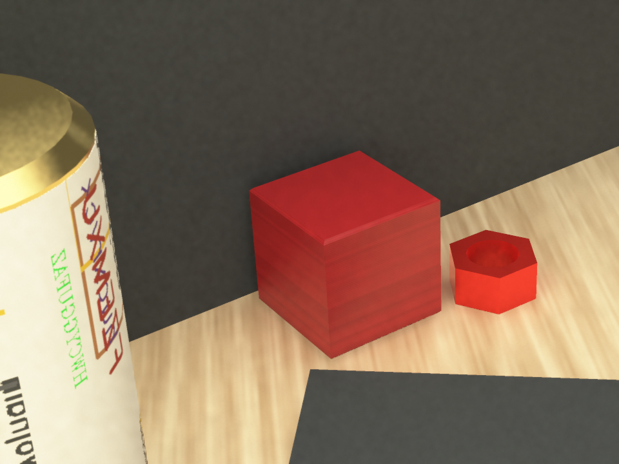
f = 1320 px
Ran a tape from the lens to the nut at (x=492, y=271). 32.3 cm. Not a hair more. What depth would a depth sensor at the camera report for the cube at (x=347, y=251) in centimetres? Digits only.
30.2

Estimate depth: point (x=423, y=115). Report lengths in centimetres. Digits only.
35

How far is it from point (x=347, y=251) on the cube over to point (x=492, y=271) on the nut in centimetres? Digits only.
4.2

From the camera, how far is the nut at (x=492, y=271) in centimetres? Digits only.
32.3

